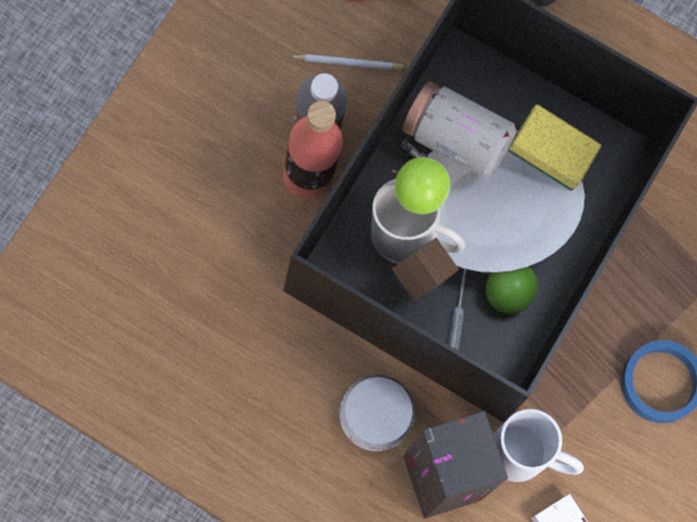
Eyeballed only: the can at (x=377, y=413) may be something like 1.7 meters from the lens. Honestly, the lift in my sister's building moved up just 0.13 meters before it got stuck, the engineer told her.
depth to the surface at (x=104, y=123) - 2.3 meters
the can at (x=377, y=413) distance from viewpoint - 2.2 meters
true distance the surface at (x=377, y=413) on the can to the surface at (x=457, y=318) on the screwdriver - 0.15 meters
